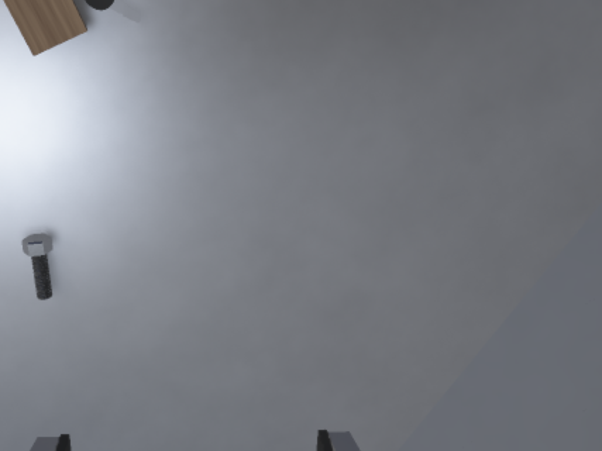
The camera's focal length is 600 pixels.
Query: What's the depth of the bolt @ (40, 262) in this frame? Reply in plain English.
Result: Measured from the camera, the bolt @ (40, 262) is 420 millimetres away.
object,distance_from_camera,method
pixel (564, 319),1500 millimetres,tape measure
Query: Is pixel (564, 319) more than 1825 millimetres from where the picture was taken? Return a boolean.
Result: False
